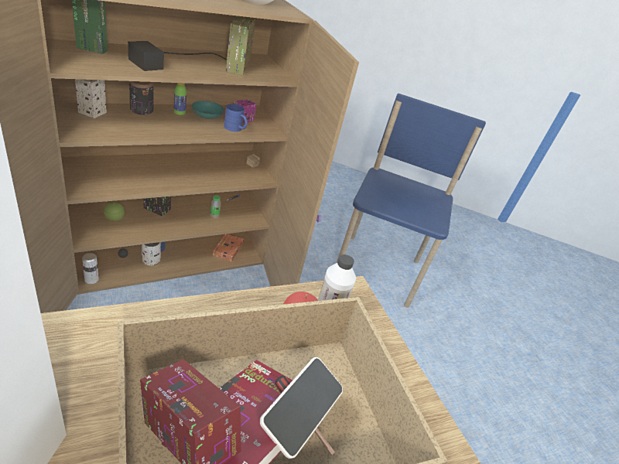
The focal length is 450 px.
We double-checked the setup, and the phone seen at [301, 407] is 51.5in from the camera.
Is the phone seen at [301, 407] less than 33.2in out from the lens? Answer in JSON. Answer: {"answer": false}
